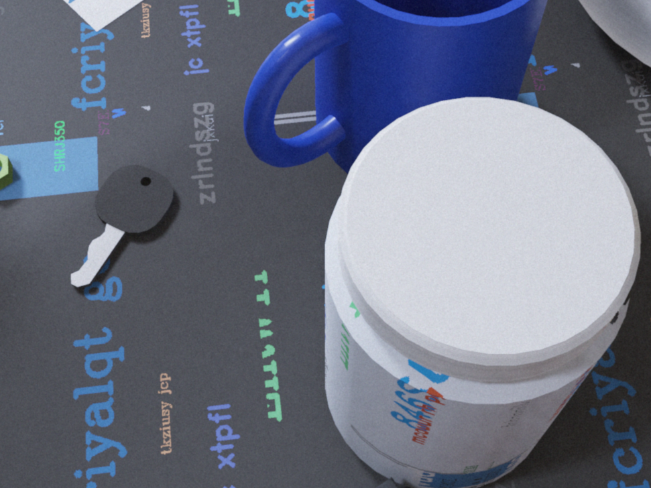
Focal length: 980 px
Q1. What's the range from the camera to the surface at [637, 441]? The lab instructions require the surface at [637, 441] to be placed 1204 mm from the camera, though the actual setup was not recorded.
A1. 325 mm

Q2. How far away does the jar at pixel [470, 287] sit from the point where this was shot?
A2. 218 mm

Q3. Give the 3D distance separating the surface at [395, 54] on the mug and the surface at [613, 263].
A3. 104 mm

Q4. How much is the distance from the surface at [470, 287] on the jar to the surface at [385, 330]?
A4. 21 mm

